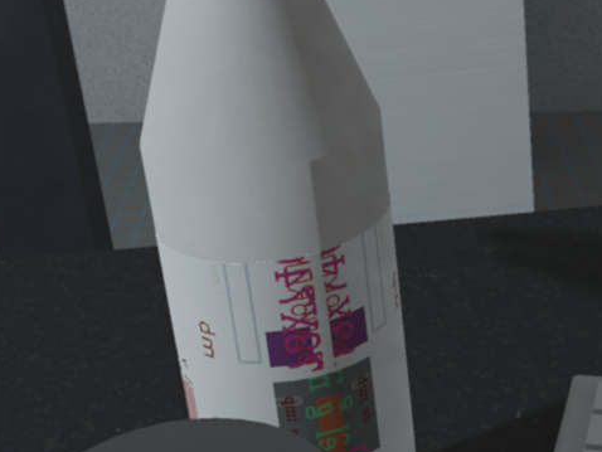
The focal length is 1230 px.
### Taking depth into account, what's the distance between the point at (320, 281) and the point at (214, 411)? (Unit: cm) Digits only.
4.8

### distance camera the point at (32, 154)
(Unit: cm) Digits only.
153.6

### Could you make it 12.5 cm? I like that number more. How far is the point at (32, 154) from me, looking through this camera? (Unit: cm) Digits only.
153.6

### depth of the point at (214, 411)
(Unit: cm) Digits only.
31.2

